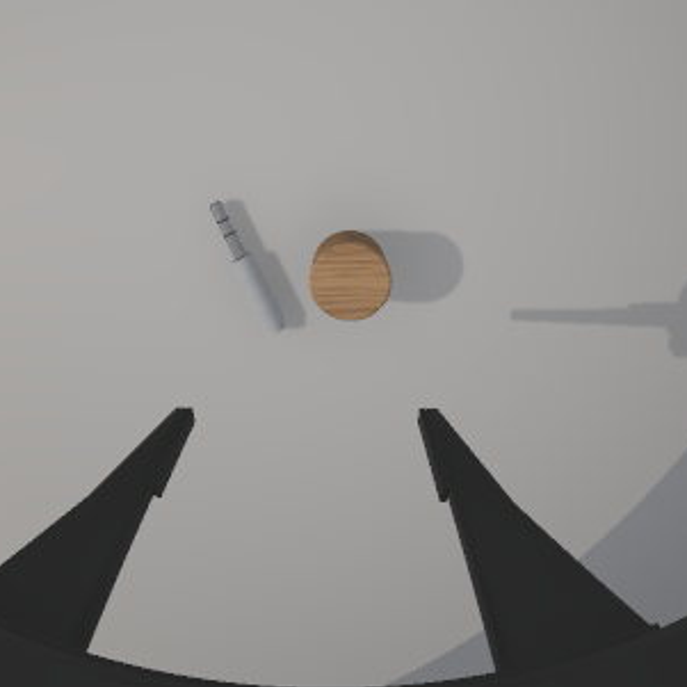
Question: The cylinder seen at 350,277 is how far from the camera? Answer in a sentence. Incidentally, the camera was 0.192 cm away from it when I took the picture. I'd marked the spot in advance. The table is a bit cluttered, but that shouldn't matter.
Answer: That 0.192 cm doesn't fit this picture. I'd estimate 0.192 m.

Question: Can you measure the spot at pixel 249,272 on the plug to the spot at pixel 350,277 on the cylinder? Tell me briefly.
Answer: Close to 0.052 m.

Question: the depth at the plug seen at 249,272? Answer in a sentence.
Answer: It's roughly 0.21 m from the lens.

